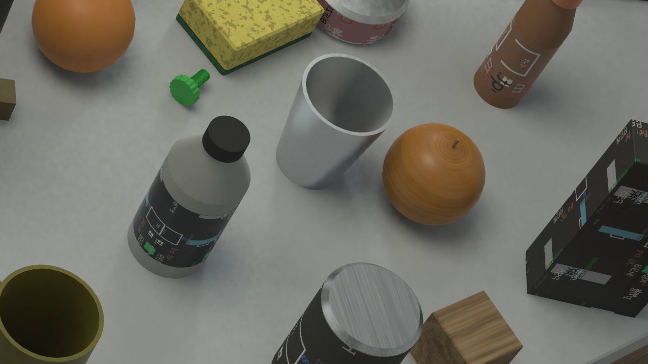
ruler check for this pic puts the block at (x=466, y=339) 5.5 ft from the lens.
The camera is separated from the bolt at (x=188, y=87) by 5.8 ft.
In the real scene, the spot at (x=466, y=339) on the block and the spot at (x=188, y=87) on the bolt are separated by 1 ft, point to point.
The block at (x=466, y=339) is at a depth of 5.5 ft.
